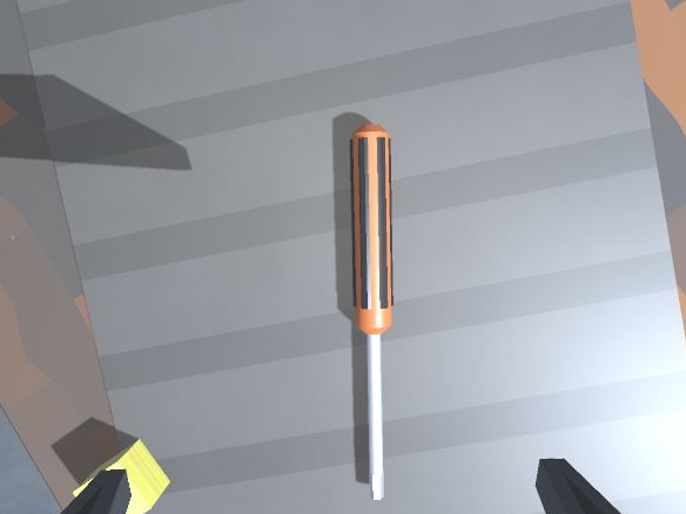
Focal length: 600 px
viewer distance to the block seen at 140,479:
226 mm
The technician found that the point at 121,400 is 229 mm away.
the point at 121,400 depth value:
229 mm
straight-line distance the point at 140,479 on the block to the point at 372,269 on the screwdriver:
113 mm
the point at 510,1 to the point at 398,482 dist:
178 mm
